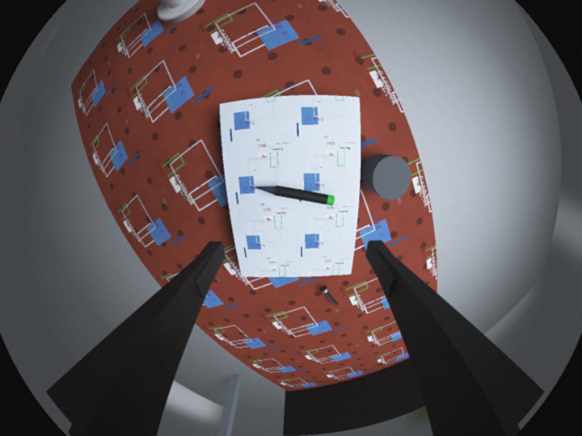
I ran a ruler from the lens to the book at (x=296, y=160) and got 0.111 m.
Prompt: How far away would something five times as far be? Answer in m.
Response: 0.555 m

